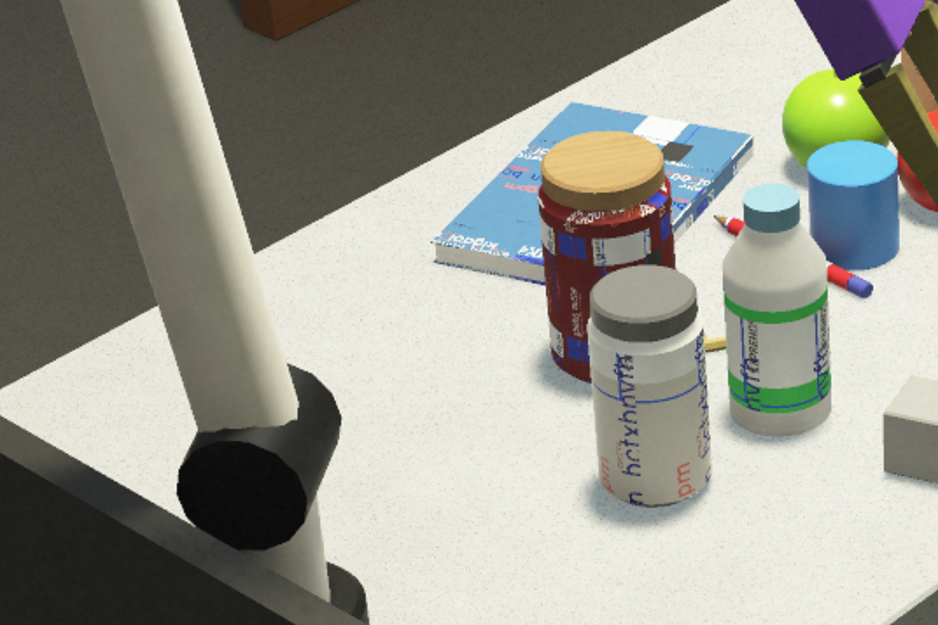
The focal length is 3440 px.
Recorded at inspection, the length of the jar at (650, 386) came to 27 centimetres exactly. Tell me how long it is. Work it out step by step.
Actual span ~ 27.0 cm (your figure)
So the length is 27.0 cm.
